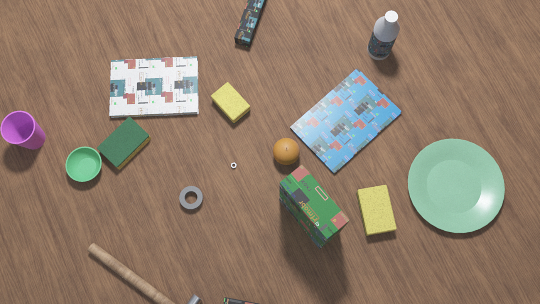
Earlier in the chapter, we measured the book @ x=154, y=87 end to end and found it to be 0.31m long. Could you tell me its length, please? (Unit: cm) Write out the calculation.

Physical span ≈ 31.0 cm (given)
There's nothing to calculate: the length is 31.0 cm.
